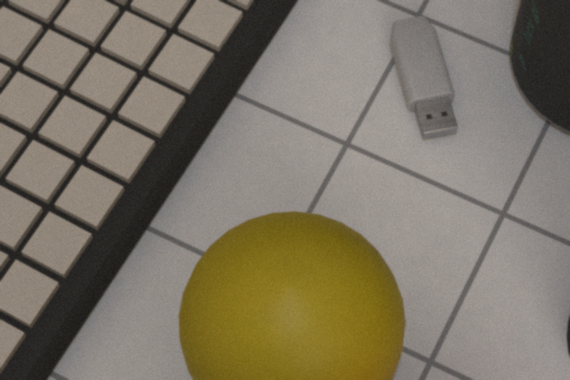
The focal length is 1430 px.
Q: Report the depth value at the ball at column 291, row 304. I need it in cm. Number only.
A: 38.9
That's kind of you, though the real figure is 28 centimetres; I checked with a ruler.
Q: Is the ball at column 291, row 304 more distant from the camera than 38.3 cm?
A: no
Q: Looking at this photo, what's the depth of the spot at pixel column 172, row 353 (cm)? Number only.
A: 32.6
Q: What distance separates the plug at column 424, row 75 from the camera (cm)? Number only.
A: 35
